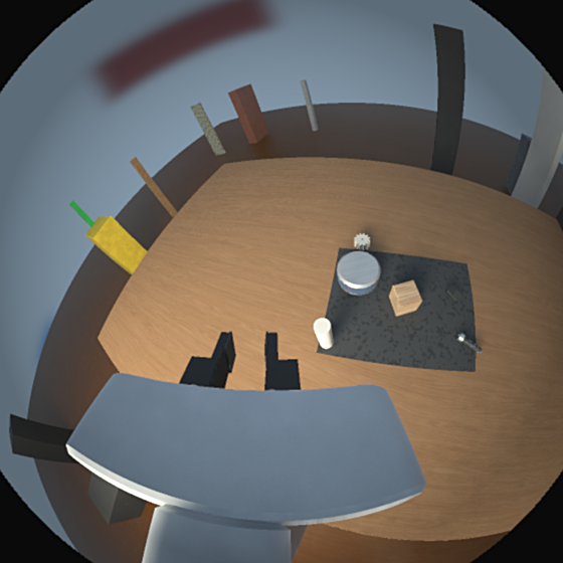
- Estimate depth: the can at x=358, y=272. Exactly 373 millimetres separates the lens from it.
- It's 373 millimetres, as stated.
